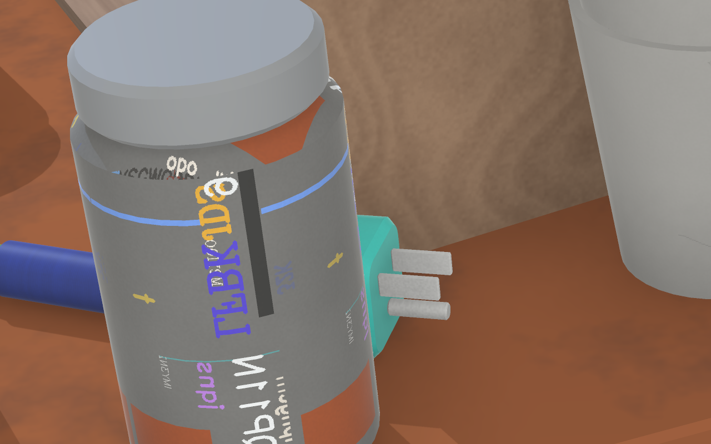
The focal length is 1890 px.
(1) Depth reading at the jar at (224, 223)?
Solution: Roughly 41.1 centimeters from the viewpoint.
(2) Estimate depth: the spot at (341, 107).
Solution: 42.8 centimeters or so.
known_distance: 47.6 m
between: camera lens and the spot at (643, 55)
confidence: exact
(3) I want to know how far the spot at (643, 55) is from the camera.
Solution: Roughly 47.6 centimeters. The 47.6 m figure must have the wrong number or unit.
